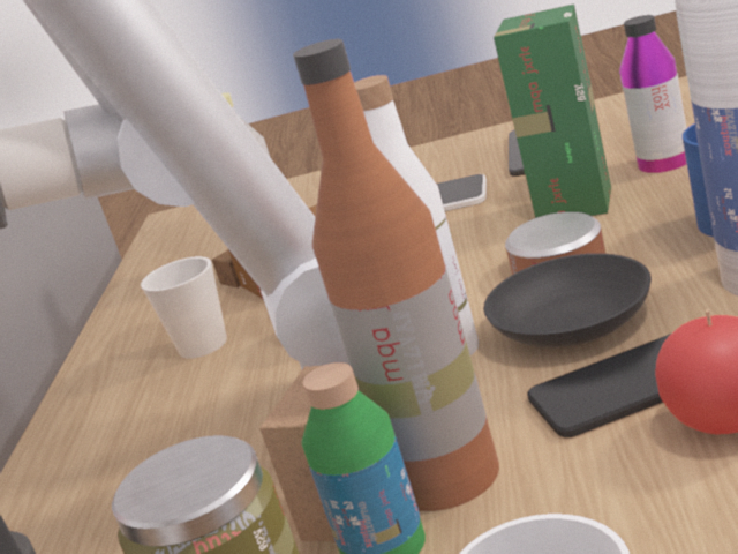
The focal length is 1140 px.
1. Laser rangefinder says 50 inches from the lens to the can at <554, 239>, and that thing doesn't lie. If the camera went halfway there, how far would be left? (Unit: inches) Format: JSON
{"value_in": 25}
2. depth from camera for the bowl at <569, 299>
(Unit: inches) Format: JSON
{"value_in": 48}
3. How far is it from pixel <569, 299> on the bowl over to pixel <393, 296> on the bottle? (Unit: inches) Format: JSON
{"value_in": 16}
